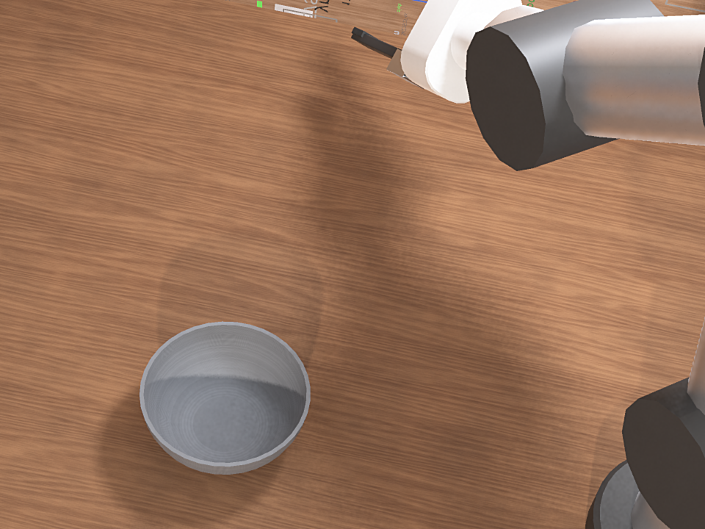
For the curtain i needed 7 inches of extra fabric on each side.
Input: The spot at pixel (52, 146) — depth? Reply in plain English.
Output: The z-distance from the camera to the spot at pixel (52, 146) is 47 inches.
